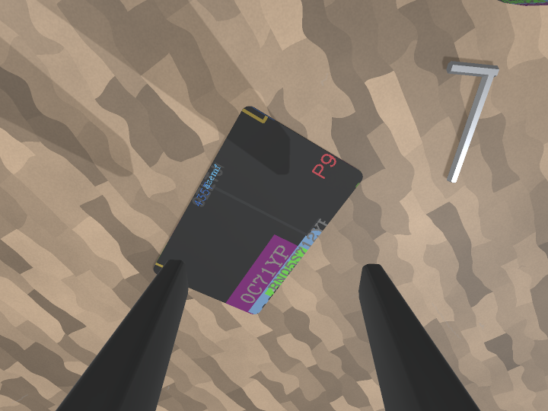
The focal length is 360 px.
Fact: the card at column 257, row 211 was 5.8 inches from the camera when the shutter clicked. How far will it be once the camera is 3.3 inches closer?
2.5 inches
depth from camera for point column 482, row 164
5.6 inches
